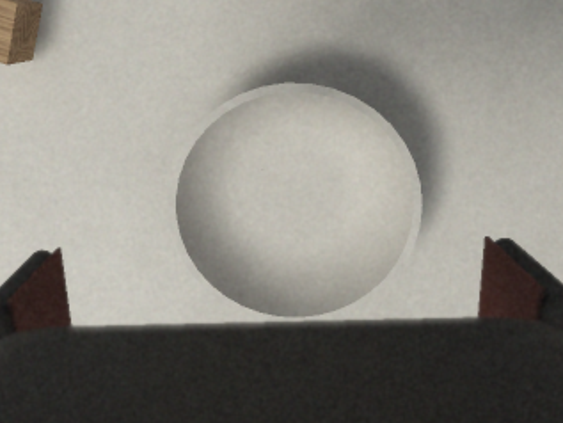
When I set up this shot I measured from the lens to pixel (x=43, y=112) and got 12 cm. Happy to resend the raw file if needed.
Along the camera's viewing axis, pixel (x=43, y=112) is 12 cm out.
